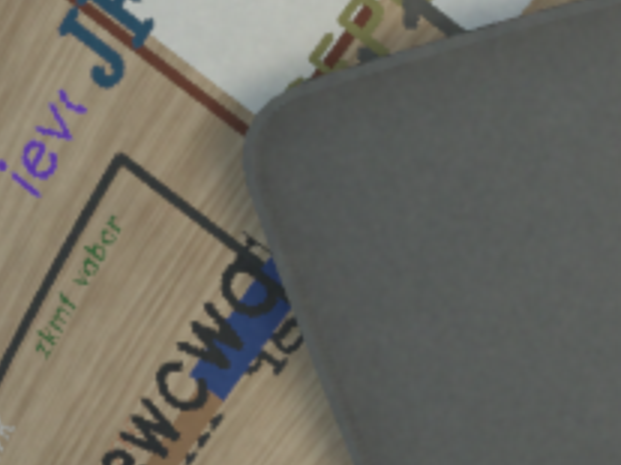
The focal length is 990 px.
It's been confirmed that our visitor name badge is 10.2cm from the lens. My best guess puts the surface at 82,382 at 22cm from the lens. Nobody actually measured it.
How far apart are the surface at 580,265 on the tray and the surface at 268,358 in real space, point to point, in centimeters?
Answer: about 8cm
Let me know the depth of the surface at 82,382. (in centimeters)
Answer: about 25.9cm
